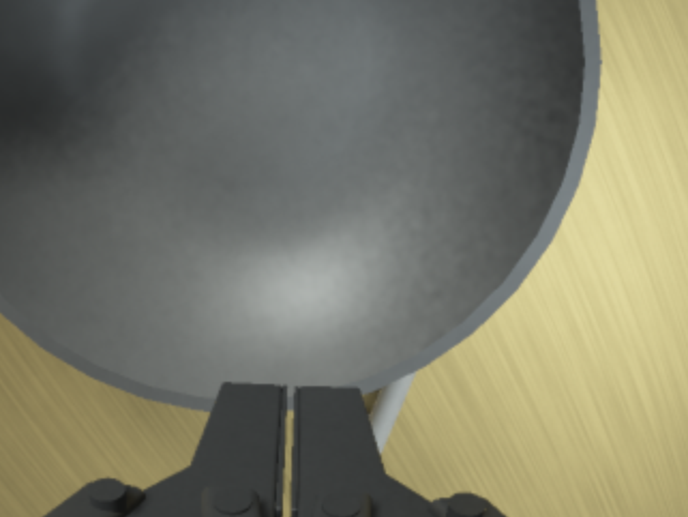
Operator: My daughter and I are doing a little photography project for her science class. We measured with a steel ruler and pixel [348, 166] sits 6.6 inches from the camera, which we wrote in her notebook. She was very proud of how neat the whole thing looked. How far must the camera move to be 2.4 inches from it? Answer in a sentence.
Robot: That would be 4.2 inches.
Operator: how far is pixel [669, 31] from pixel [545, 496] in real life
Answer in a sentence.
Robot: A straight line from pixel [545, 496] to pixel [669, 31] would be 5.7 inches long.
